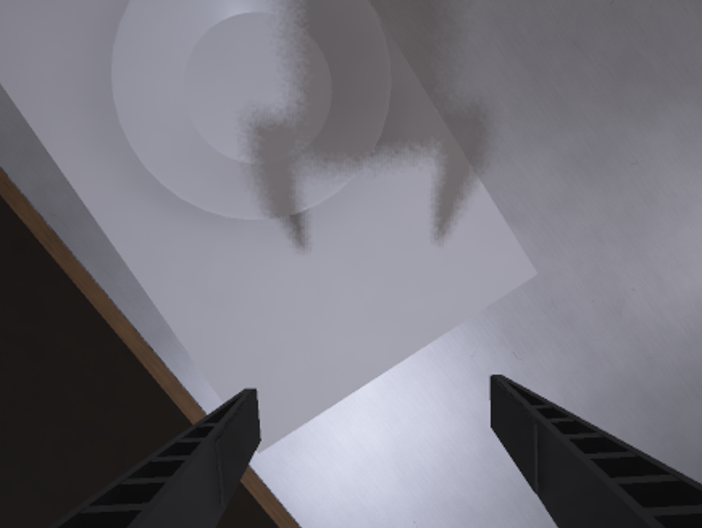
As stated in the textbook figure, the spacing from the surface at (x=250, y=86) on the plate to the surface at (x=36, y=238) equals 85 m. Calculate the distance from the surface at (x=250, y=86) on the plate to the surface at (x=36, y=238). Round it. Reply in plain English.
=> About 85 cm, going by the photo. Is 85 m a typo?
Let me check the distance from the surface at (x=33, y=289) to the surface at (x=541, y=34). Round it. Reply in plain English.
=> roughly 87 cm
